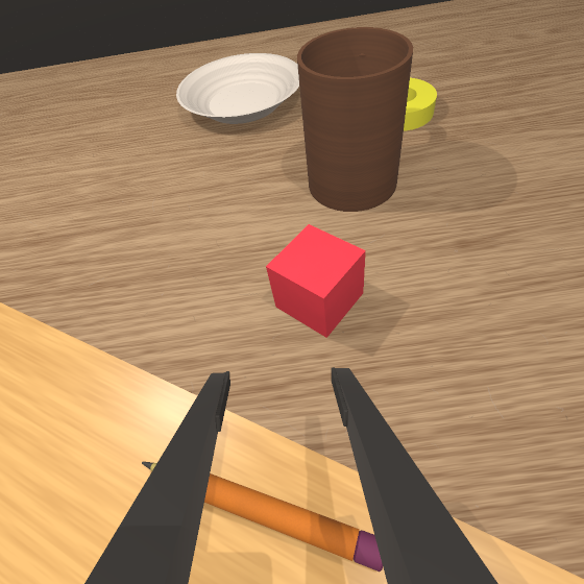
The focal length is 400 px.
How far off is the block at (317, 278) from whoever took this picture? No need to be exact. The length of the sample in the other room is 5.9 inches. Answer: 10 inches
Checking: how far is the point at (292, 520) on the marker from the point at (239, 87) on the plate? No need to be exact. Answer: 18 inches
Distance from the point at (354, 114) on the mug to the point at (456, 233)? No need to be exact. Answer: 5 inches
